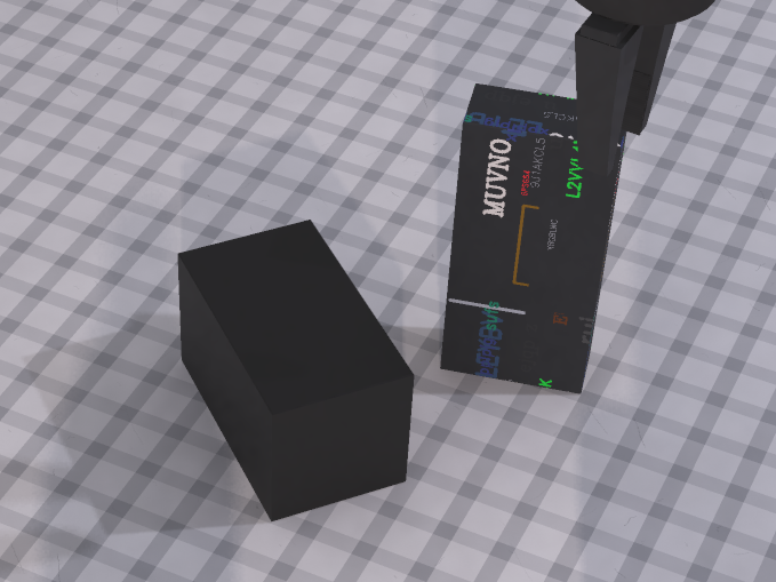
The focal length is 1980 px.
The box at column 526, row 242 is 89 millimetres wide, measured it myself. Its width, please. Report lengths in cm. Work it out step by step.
Physical size ≈ 8.9 cm, as given
So the width is 8.9 cm.
